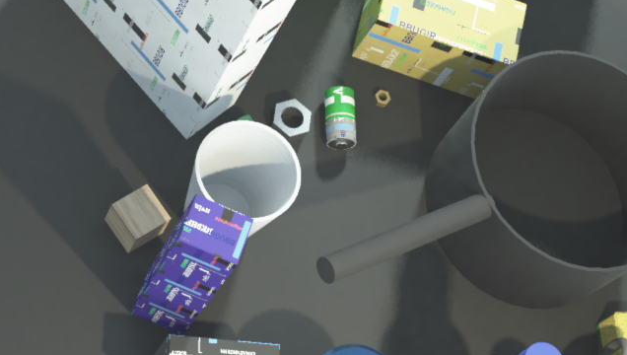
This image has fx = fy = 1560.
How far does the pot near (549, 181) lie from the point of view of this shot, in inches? About 56.1 inches
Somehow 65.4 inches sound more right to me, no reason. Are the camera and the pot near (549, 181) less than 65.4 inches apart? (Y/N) Y
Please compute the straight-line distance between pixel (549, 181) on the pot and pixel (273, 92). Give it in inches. About 10.5 inches
